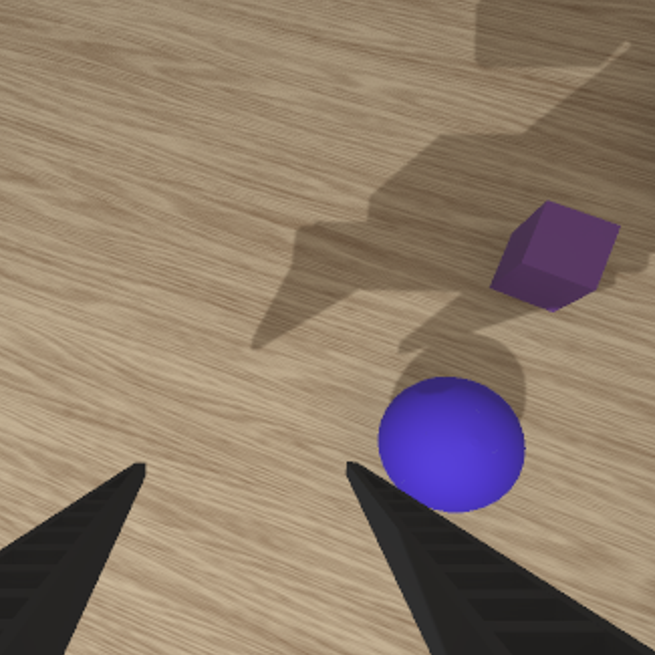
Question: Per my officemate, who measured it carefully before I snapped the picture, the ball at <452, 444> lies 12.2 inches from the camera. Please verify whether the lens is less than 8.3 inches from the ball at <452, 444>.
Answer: no

